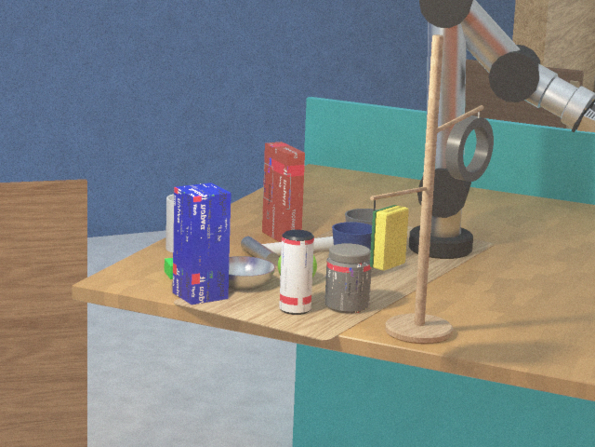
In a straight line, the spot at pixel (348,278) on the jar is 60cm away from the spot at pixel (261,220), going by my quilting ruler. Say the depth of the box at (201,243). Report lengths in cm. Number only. 255
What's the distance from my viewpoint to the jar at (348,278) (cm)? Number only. 254
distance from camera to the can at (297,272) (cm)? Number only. 252
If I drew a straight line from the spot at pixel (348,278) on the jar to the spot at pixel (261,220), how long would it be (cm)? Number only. 60
